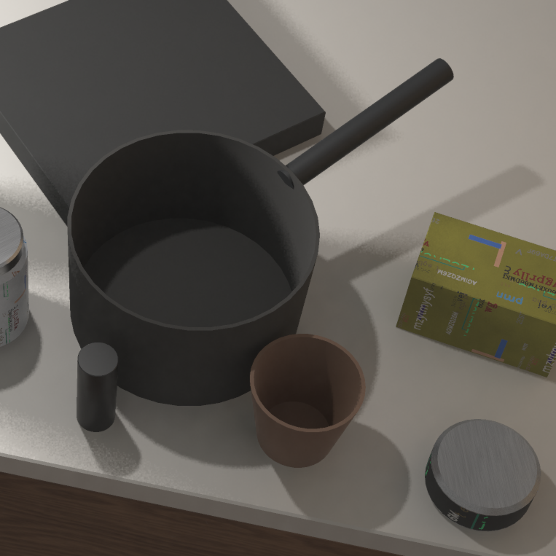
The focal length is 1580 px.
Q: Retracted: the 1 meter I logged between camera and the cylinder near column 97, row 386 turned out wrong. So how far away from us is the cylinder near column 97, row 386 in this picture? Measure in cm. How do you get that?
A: Real size: about 3.0 cm
Endpoints: (77, 386), (116, 387)
Size in pixels = sqrt((116 - 77)^2 + (387 - 386)^2) = 39 px
Depth = focal length * real size / size in pixels = 1580 * 3.0 / 39 = 121.5 cm
